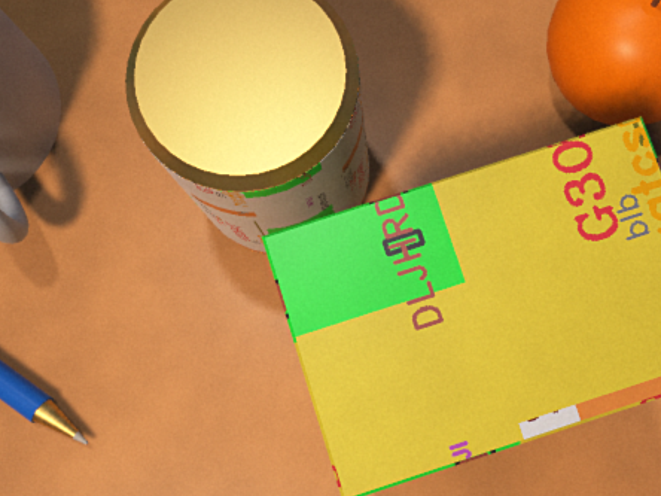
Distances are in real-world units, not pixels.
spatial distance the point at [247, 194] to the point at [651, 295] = 129 mm
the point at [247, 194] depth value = 283 mm
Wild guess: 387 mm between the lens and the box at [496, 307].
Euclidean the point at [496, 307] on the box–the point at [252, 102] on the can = 111 mm
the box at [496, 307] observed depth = 213 mm
